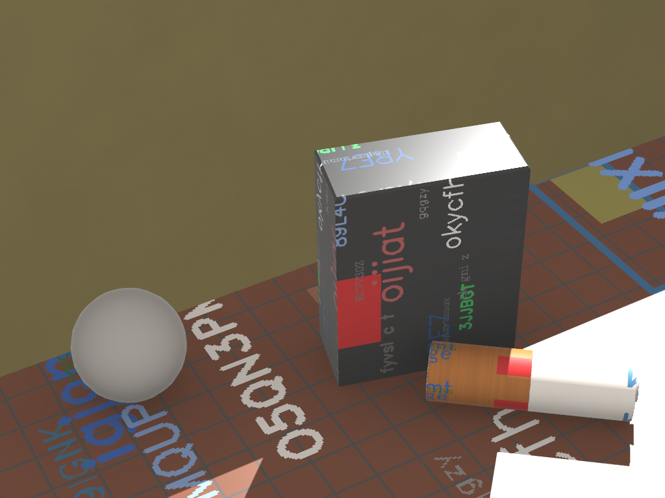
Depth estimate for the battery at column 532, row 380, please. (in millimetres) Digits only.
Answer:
451
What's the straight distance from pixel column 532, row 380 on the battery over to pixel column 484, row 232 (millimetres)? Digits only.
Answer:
53
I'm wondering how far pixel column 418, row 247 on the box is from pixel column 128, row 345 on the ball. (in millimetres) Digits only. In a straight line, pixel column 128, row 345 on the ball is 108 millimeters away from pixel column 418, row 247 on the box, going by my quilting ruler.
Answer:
108
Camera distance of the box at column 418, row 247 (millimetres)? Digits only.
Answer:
472
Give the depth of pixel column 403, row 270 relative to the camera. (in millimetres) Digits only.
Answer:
477
